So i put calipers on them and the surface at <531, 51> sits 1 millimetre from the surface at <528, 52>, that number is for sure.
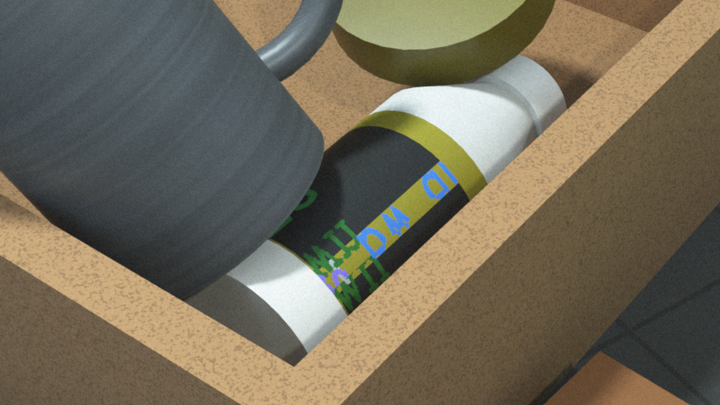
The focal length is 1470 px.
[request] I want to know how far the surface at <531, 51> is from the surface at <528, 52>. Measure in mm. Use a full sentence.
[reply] The 3D distance between the surface at <531, 51> and the surface at <528, 52> comes to 1 millimetre.
